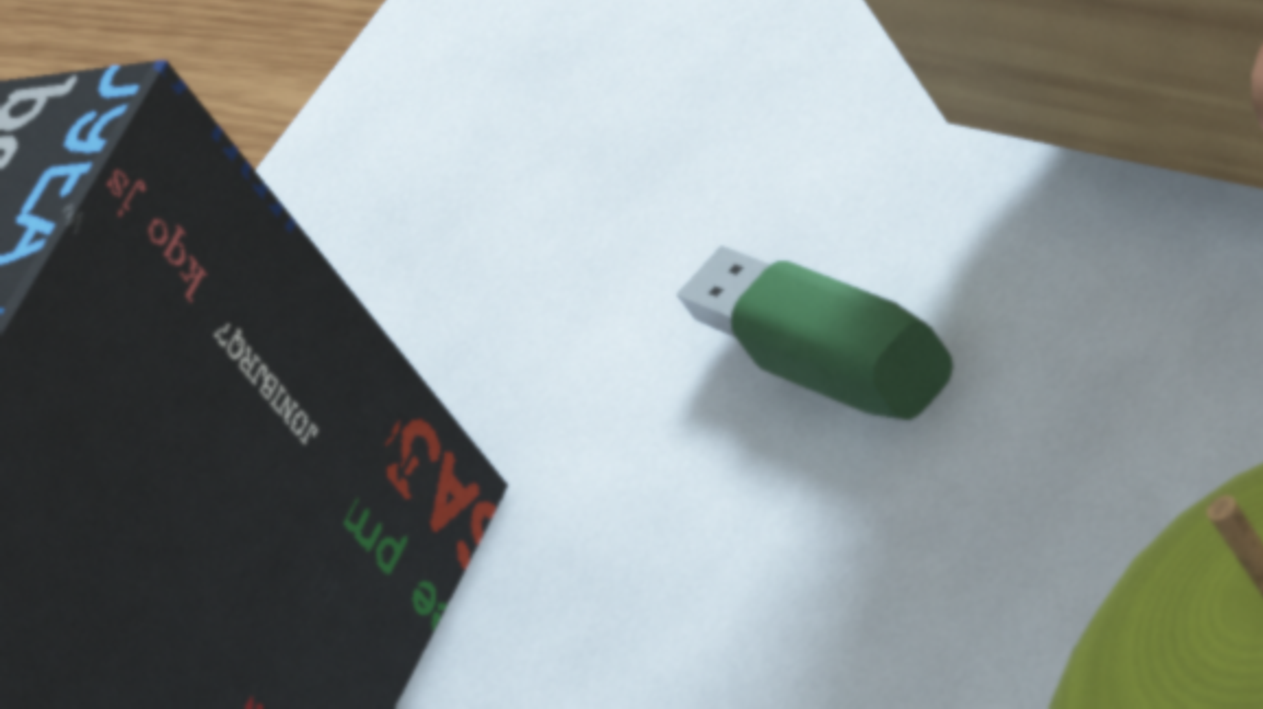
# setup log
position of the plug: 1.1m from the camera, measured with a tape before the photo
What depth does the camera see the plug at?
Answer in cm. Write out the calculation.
Depth = 110.0 cm (as stated)
So the depth is 110.0 cm.
